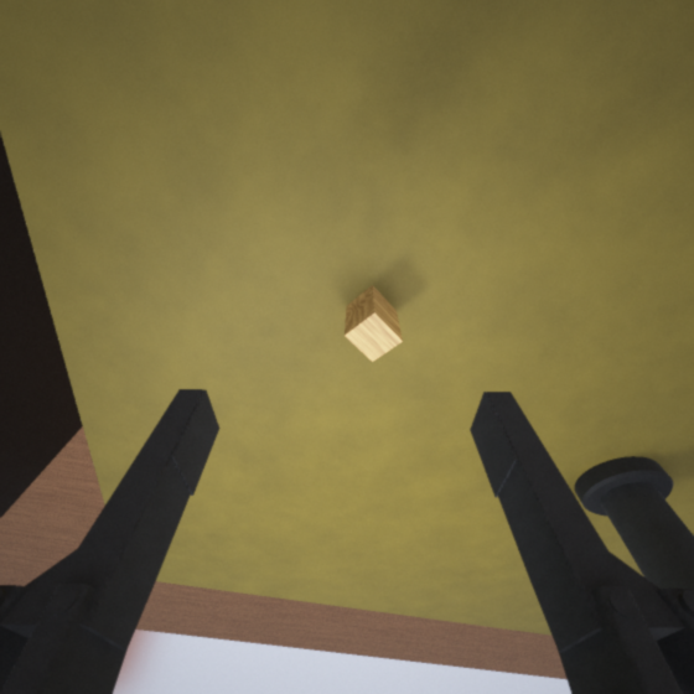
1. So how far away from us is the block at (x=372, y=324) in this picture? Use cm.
The depth is 21.5 centimeters.
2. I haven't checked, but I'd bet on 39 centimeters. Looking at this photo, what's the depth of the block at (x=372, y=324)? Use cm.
About 21.5 centimeters.
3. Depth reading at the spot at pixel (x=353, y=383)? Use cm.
The spot at pixel (x=353, y=383) sits about 30.3 centimeters away.
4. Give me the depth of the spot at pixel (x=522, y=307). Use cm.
About 25.3 centimeters from the camera.
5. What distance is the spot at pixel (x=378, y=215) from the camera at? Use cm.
21.6 centimeters from the camera.
